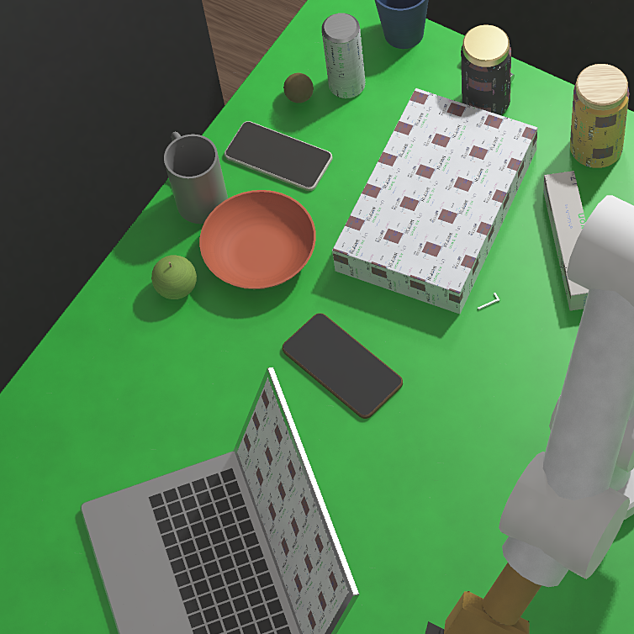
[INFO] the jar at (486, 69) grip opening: 0.07 m.
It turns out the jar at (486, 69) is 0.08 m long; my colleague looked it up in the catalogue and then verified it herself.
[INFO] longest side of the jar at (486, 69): 0.08 m.
